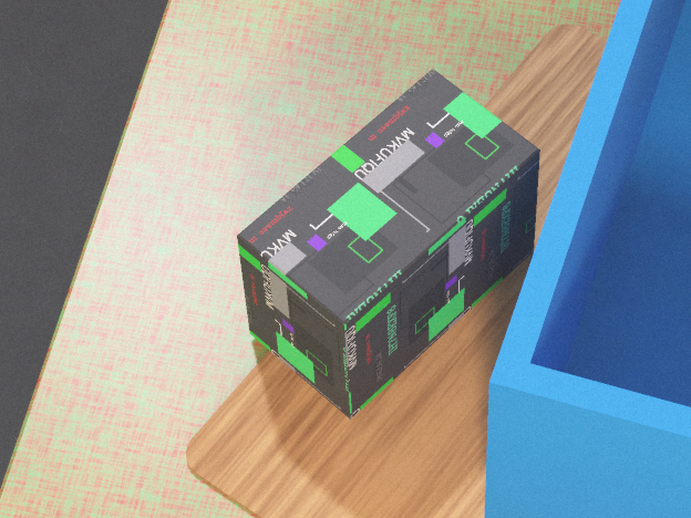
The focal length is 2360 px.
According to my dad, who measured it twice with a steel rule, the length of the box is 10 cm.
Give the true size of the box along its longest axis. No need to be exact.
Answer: It's 10 cm, as stated.
